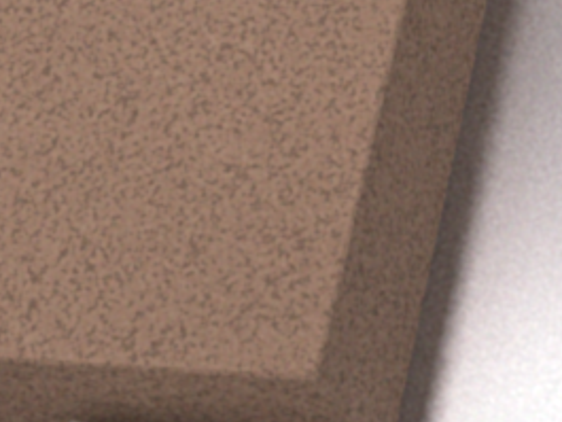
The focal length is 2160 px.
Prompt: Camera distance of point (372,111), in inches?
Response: 20.1 in

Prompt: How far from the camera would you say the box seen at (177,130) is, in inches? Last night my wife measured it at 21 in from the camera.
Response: 21 in

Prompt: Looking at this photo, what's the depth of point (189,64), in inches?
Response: 21.4 in

